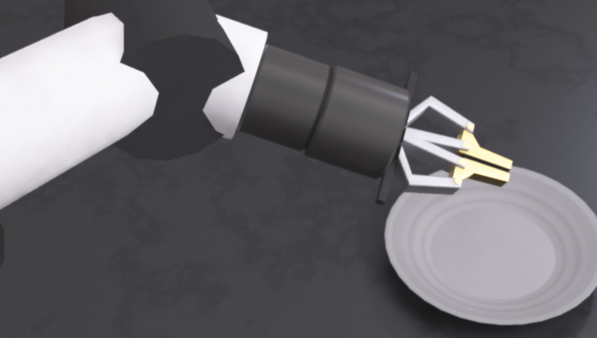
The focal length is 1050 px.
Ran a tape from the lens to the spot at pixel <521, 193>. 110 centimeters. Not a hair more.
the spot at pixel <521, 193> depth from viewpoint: 110 centimeters
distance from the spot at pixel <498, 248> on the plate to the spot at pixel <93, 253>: 41 centimeters
